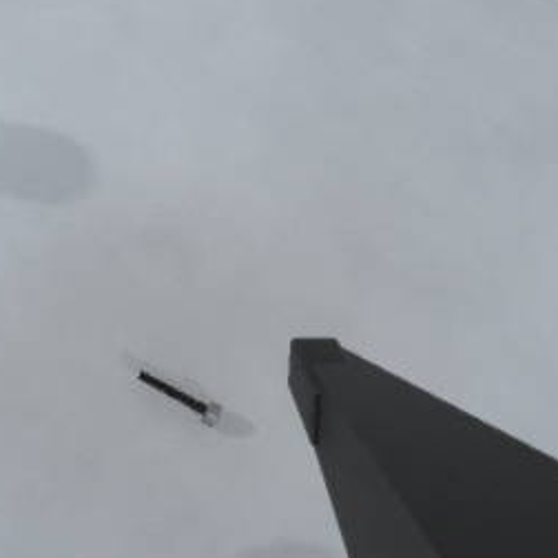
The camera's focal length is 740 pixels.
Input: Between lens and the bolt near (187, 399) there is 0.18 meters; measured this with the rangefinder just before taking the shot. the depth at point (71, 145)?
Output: Depth: 0.21 meters.
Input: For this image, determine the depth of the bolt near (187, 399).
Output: You said it's 0.18 meters.
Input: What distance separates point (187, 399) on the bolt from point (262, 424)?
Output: Straight line: 0.02 meters.
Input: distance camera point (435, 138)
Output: Depth: 0.28 meters.
